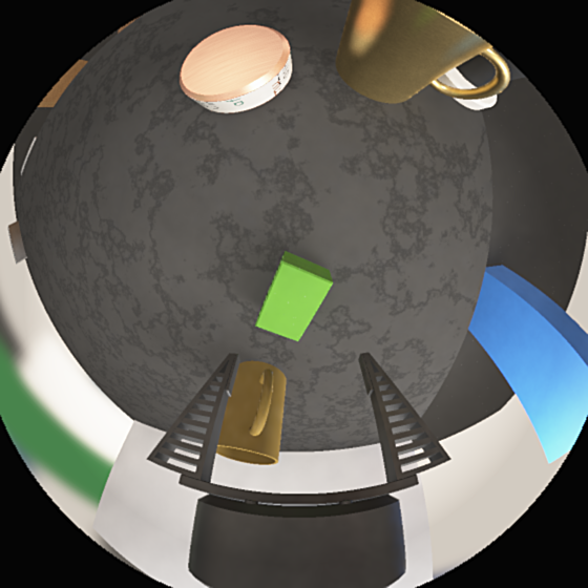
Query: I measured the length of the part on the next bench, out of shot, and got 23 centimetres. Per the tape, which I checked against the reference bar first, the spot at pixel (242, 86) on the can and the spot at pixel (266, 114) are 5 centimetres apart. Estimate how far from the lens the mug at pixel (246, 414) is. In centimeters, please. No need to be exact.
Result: 22
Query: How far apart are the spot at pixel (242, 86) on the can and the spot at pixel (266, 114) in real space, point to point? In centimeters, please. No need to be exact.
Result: 5
